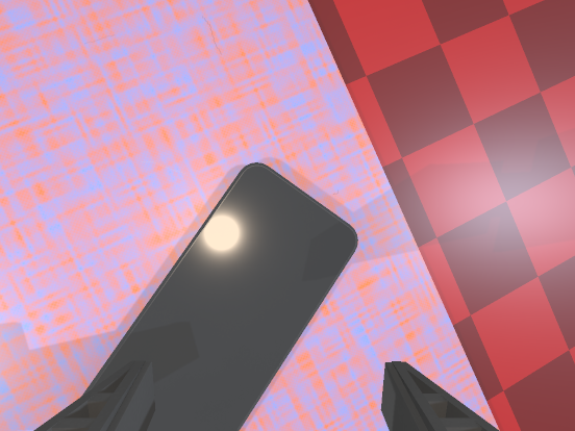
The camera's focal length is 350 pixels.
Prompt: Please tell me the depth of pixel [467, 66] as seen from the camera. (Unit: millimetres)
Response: 211

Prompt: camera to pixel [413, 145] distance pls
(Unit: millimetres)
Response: 204

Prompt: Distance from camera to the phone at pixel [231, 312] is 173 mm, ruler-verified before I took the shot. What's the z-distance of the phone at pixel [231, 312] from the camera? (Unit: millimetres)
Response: 173

